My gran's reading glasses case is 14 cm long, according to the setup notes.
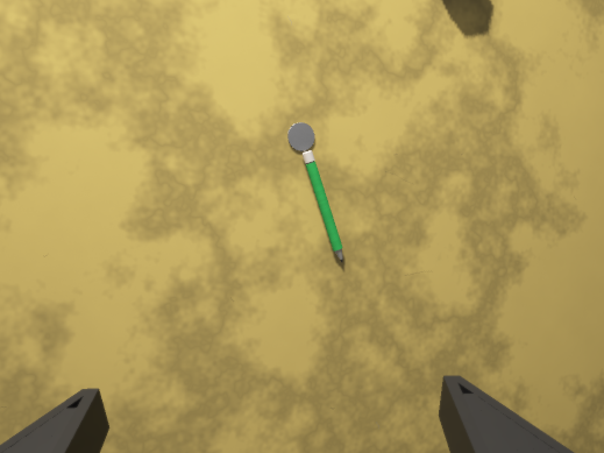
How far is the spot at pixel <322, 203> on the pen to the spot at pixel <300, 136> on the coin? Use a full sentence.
Going straight from the spot at pixel <322, 203> on the pen to the spot at pixel <300, 136> on the coin covers 5.4 cm.
